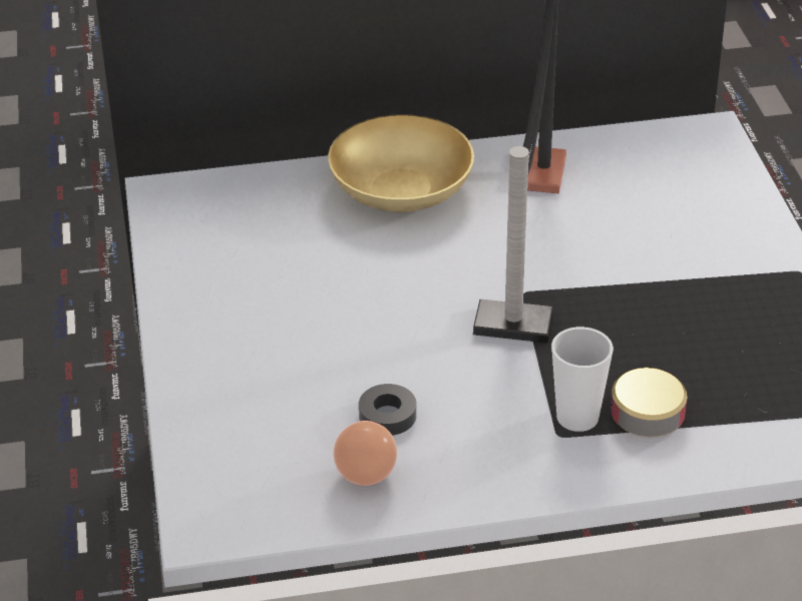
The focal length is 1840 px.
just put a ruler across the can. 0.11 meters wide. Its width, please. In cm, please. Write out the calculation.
Real size ≈ 11.0 cm (from the question)
There's nothing to calculate: the width is 11.0 cm.
